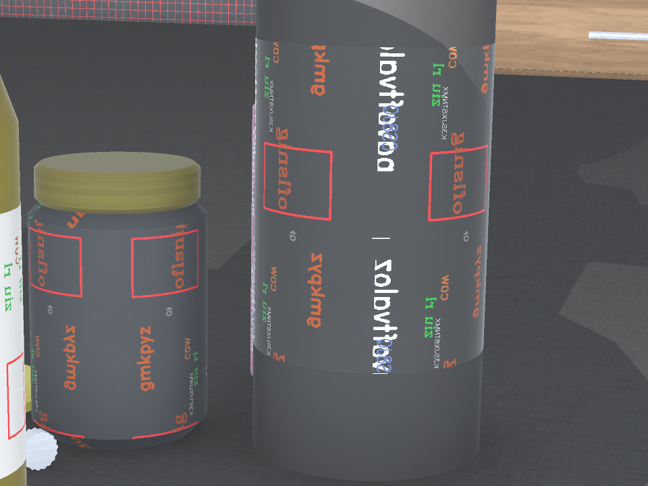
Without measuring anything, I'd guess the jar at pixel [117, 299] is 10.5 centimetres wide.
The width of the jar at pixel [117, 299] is 6.7 centimetres.
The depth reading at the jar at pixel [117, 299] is 54.4 centimetres.
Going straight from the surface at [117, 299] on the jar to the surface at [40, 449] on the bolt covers 6.1 centimetres.
